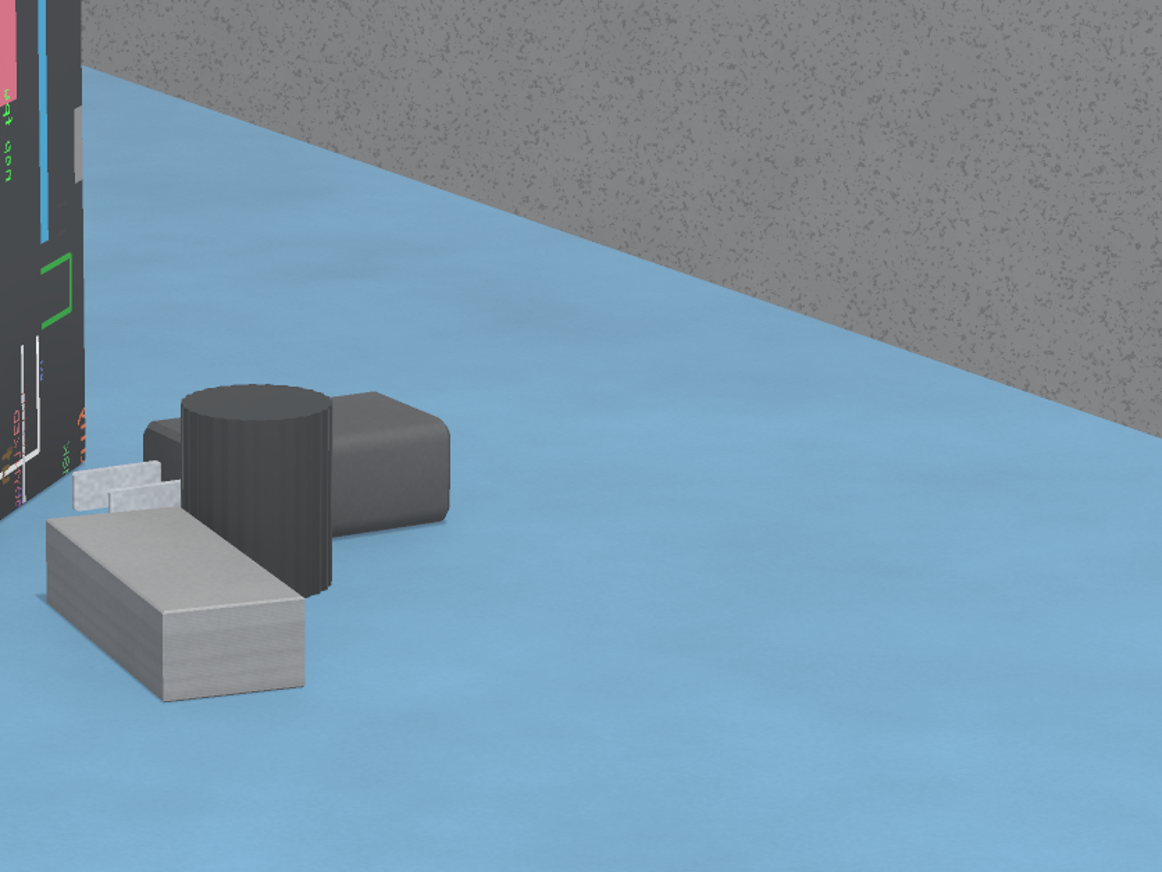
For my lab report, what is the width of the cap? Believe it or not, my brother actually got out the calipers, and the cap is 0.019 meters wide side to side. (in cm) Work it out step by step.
True size = 1.9 cm (from the question)
So the width is 1.9 cm.
